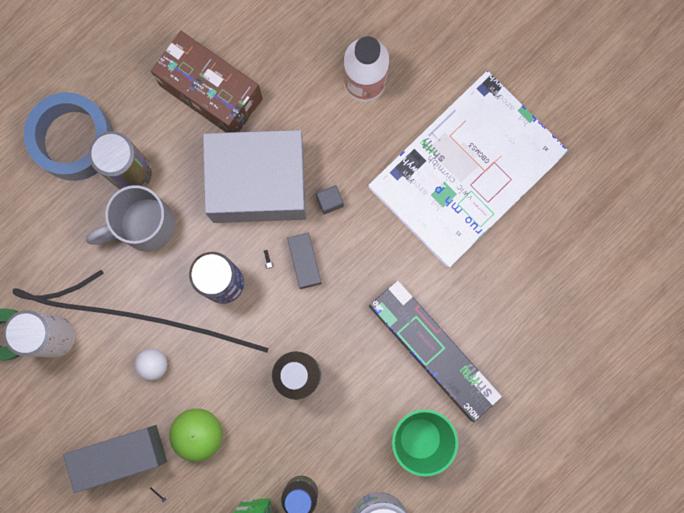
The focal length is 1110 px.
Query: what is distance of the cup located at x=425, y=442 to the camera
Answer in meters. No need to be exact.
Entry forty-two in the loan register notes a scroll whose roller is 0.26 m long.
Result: About 1.4 m from the camera.
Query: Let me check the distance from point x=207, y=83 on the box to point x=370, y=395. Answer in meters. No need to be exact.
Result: Estimated: 0.4 m.
